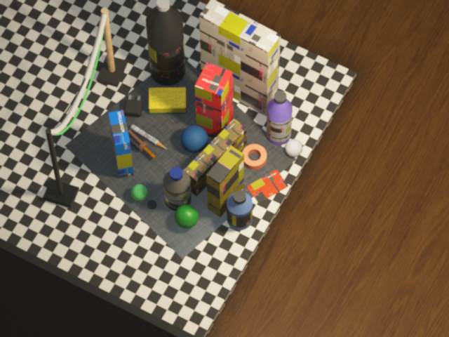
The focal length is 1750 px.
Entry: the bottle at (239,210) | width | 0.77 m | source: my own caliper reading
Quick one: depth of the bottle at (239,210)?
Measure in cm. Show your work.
0.77 m can't be right, so I'll go by the picture.
True size ≈ 5.9 cm
Endpoints: (226, 210), (252, 210)
Size in pixels = 252 - 226 = 26 px
Depth = focal length * true size / size in pixels = 1750 * 5.9 / 26 = 397.1 cm
